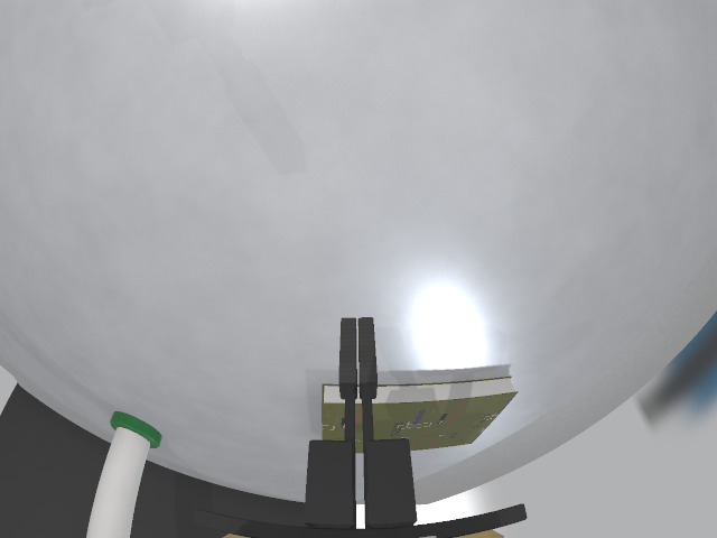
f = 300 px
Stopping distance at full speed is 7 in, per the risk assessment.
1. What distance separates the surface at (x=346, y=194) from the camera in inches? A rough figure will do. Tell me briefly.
It's about 6 in away.
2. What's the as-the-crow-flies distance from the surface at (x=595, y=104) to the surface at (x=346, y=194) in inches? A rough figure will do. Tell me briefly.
Somewhere around 6 in.
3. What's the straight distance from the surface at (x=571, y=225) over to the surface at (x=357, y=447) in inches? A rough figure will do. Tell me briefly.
I get 12 in.
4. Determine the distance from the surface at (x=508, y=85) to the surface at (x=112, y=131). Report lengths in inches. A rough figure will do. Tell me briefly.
Around 8 in.
